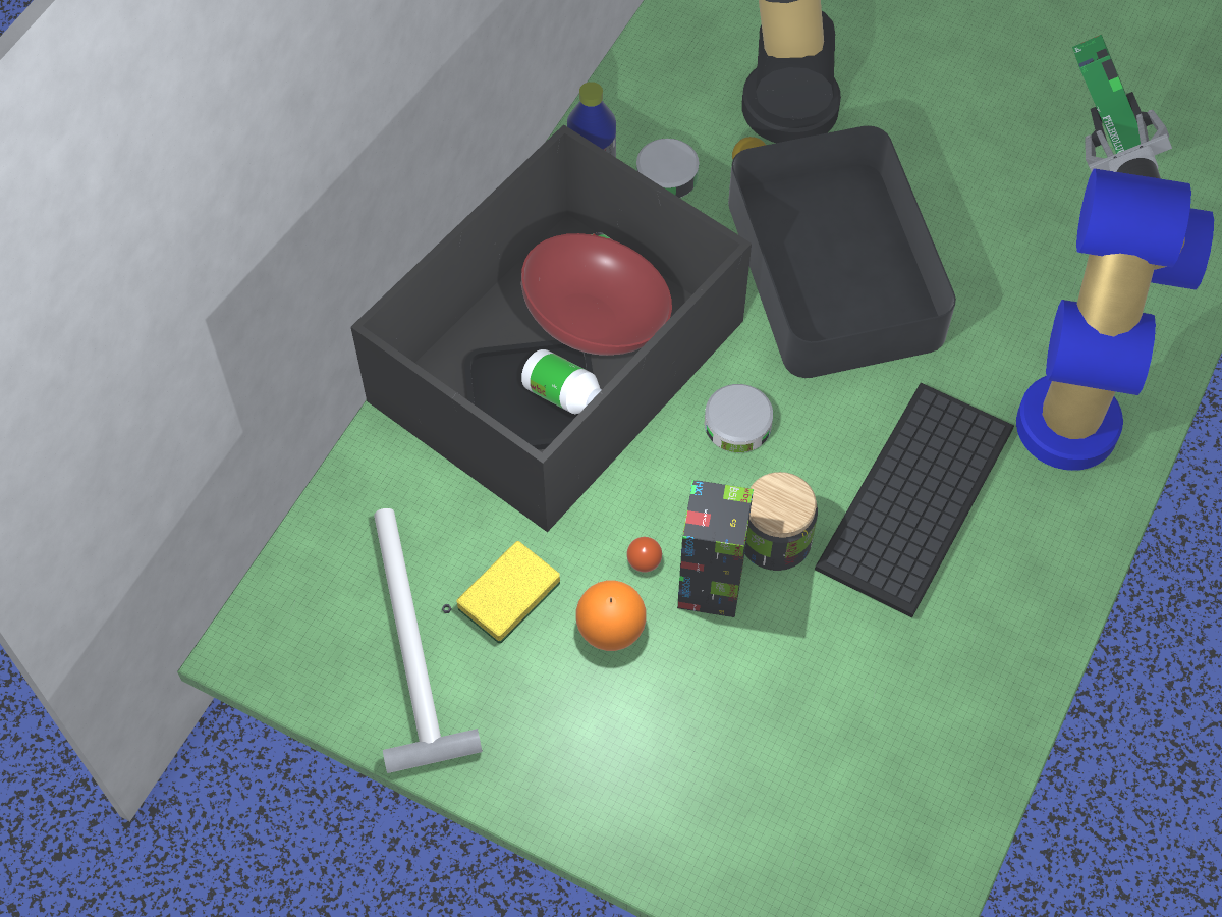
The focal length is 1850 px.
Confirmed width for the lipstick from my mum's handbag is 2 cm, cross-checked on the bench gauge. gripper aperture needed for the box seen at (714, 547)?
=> roughly 7 cm
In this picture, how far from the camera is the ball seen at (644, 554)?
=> roughly 221 cm
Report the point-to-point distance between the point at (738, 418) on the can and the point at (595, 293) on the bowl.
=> roughly 24 cm
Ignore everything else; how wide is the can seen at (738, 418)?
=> roughly 8 cm
